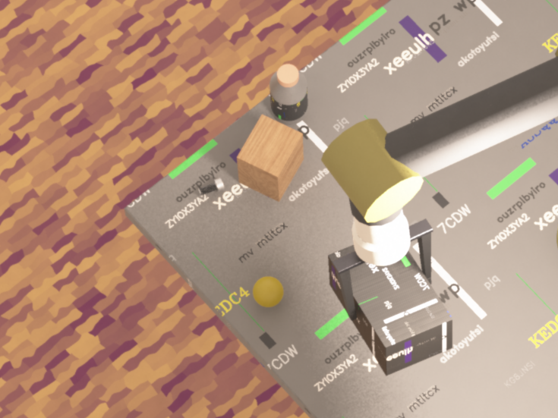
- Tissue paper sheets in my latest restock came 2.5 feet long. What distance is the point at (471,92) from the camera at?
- 13.6 feet
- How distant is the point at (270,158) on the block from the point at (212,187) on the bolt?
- 0.4 feet
